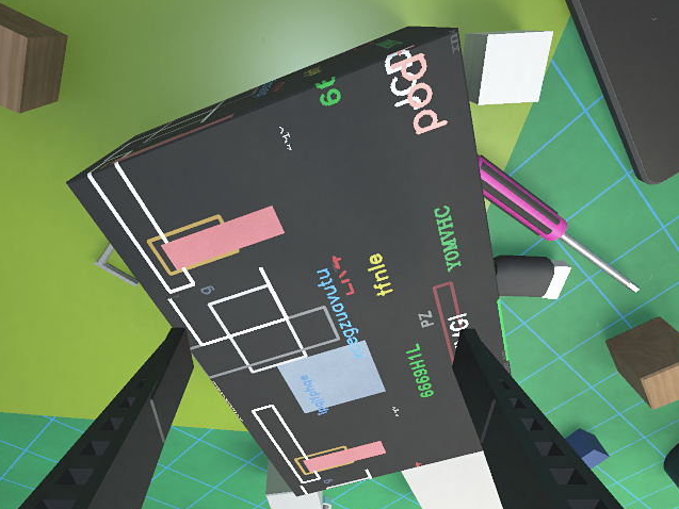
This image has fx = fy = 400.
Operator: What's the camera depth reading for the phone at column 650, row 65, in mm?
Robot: 195 mm.
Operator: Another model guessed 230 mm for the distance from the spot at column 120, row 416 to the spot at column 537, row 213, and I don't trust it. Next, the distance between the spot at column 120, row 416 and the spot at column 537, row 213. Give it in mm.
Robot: 214 mm.
